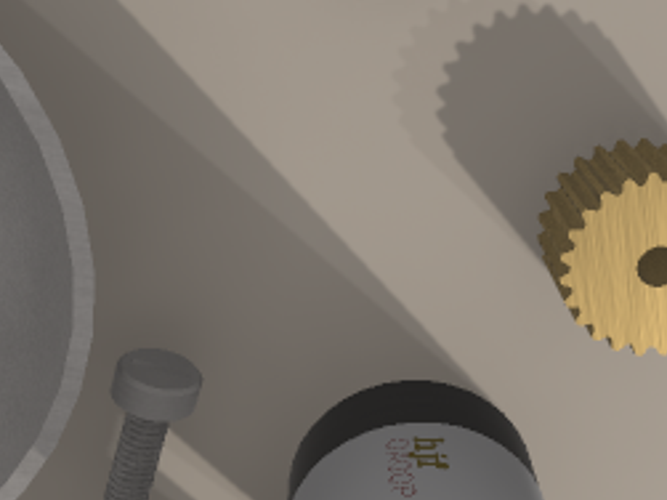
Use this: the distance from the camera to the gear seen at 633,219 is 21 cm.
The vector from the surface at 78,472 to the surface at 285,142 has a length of 10 cm.
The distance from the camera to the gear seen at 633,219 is 21 cm.
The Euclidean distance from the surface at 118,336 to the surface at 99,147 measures 4.7 cm.
